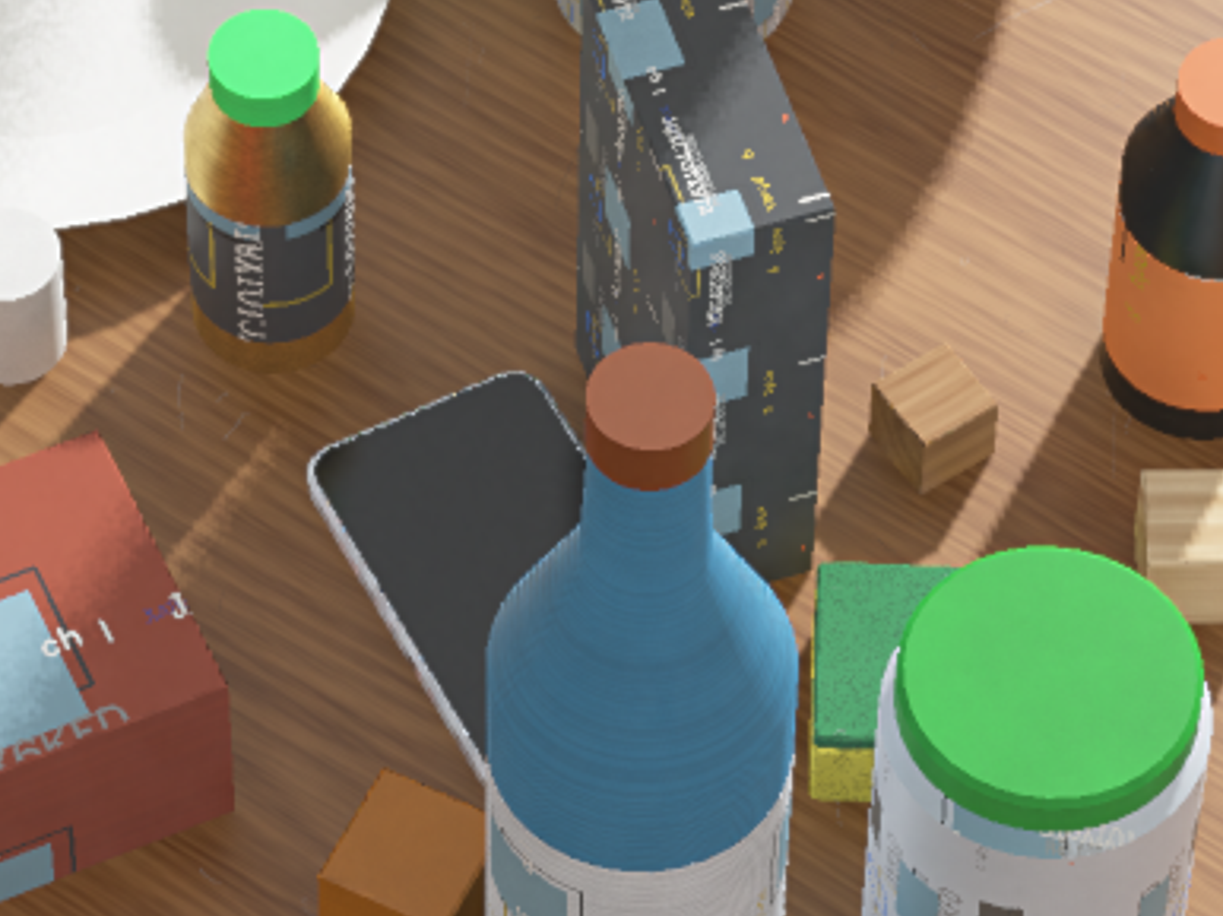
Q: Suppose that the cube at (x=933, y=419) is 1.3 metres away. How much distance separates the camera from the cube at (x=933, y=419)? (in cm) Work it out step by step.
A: Distance from the camera ≈ 130.0 cm (your figure)
There's nothing to calculate: the depth is 130.0 cm.
